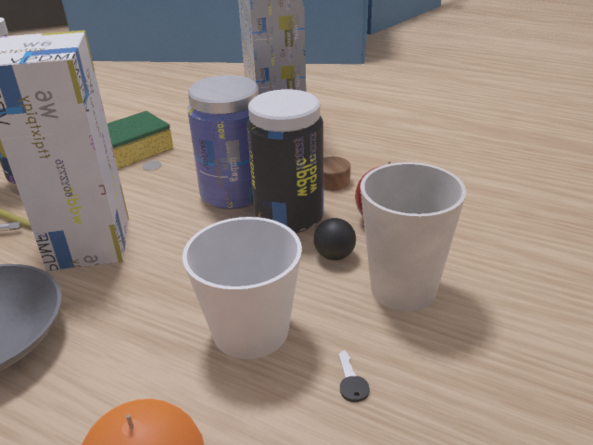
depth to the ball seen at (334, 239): 0.533 m
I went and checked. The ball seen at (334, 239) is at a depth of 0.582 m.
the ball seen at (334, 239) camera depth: 0.582 m
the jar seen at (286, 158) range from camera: 0.591 m
